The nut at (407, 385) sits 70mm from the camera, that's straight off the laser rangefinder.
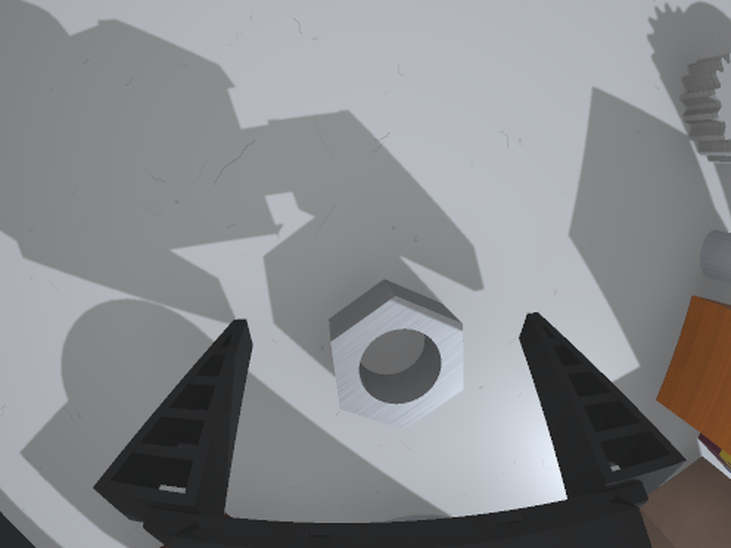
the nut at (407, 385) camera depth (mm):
70
